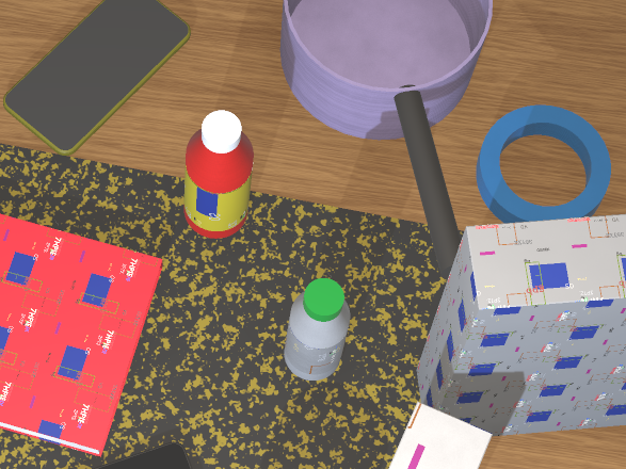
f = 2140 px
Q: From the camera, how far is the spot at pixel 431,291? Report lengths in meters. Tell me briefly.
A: The depth of the spot at pixel 431,291 is 1.74 m.
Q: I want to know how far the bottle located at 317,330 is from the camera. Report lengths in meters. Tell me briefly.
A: Measured from the camera, the bottle located at 317,330 is 1.61 m away.
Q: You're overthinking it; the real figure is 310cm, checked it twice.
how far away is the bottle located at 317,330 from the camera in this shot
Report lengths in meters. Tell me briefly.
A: The distance between the lens and the bottle located at 317,330 is 3.1 m.
